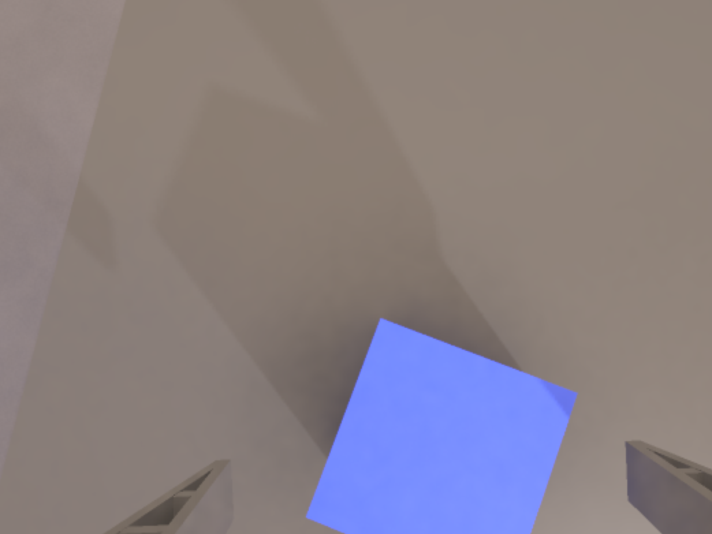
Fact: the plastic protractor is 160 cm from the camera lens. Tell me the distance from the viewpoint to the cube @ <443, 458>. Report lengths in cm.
11.9 centimetres.
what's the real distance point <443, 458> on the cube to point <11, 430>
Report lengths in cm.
14.2 centimetres.
